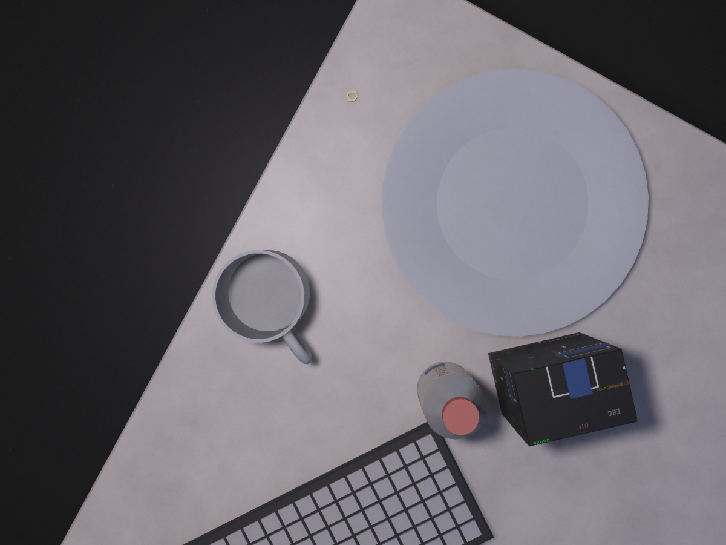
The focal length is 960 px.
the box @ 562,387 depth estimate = 797 millimetres
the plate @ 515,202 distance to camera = 948 millimetres
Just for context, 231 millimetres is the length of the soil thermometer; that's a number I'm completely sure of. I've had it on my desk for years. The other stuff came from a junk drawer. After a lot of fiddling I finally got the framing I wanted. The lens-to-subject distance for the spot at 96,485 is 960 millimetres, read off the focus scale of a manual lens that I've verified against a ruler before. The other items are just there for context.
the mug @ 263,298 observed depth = 951 millimetres
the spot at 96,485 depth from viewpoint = 960 millimetres
